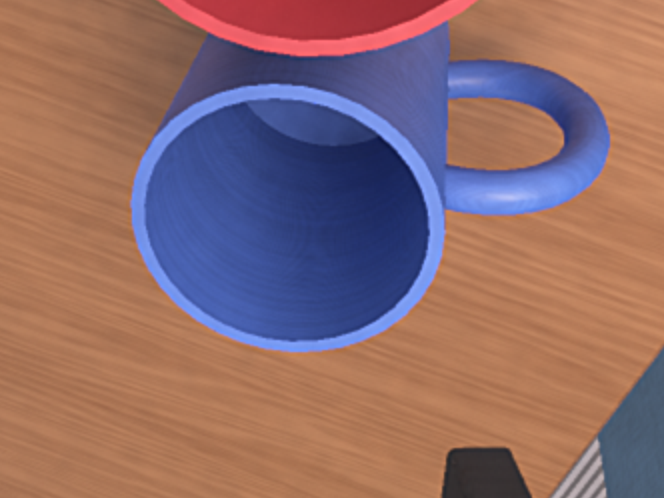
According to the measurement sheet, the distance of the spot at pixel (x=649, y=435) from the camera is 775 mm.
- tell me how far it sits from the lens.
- Depth: 775 mm.
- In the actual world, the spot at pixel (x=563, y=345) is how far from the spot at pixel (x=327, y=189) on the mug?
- I get 110 mm.
